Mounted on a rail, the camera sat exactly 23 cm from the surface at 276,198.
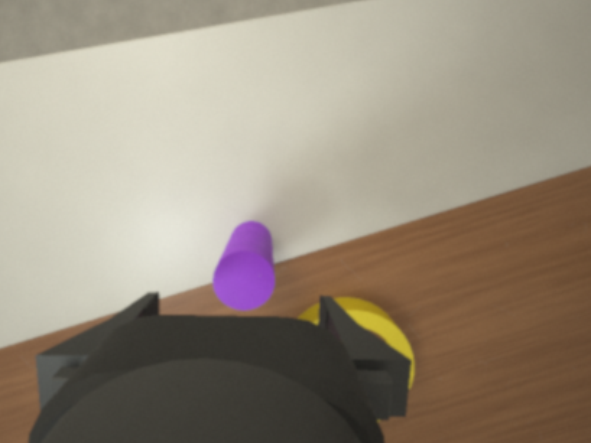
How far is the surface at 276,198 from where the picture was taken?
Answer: 23 cm
